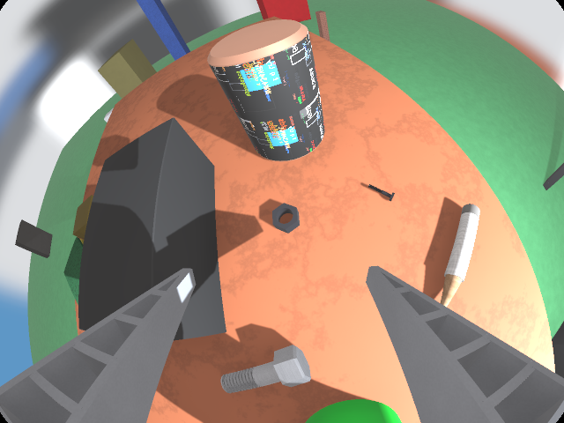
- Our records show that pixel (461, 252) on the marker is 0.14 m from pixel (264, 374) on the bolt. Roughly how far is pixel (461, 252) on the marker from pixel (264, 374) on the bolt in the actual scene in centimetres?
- 14cm
